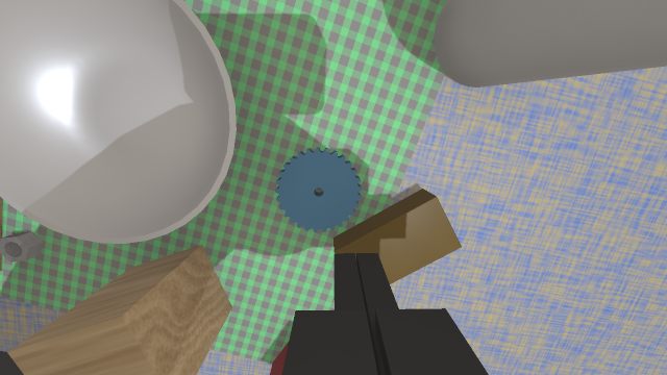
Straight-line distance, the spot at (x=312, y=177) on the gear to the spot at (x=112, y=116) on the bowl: 119 mm.
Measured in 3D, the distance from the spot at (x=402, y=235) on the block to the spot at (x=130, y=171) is 166 mm.
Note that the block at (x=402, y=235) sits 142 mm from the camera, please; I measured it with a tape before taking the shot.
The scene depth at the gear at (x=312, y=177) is 144 mm.
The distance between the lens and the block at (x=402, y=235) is 142 mm.
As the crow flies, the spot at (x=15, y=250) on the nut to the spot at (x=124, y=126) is 111 mm.
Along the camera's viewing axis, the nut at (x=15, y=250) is 155 mm out.
